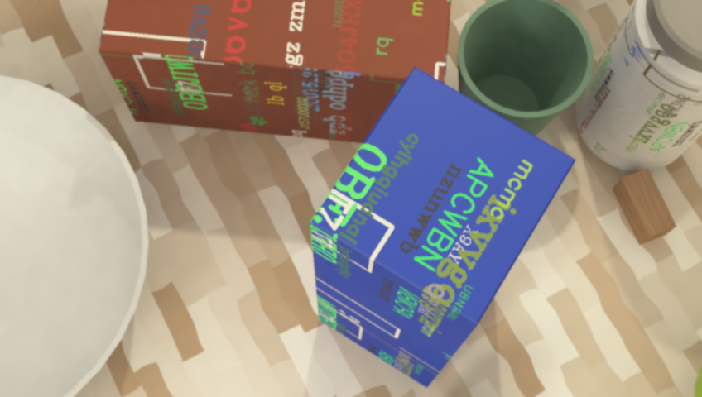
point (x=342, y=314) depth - 47.5 cm
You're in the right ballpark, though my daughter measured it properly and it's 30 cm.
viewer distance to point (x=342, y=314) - 30 cm
